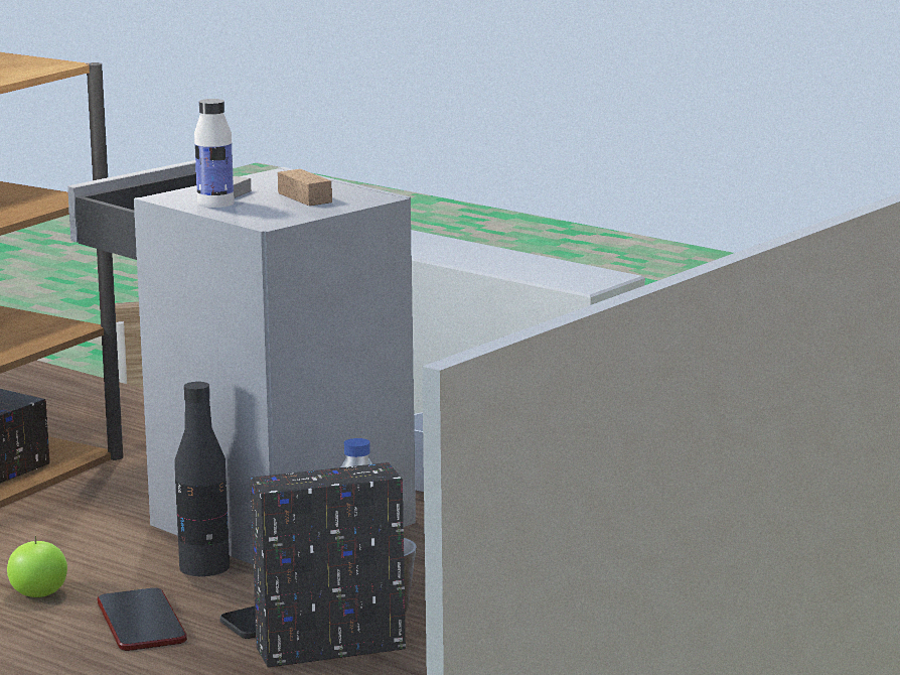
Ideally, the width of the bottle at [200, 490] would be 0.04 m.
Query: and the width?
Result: 0.06 m.
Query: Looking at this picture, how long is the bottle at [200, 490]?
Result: 0.24 m.
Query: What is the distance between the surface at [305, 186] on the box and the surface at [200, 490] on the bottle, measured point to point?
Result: 0.38 m.
